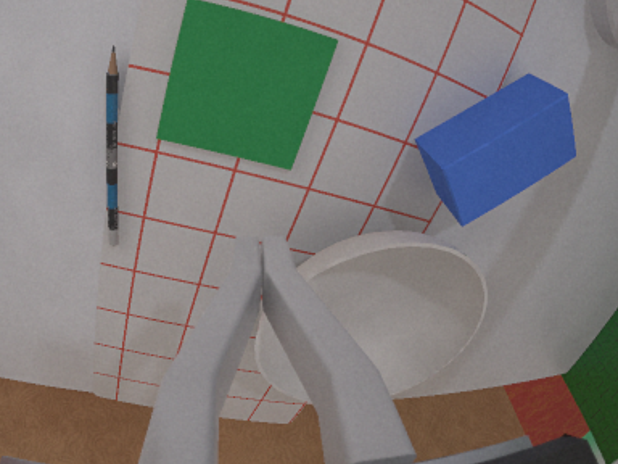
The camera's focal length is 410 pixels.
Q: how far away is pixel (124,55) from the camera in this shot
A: around 208mm
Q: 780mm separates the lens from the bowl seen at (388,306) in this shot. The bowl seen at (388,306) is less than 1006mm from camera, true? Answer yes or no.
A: yes
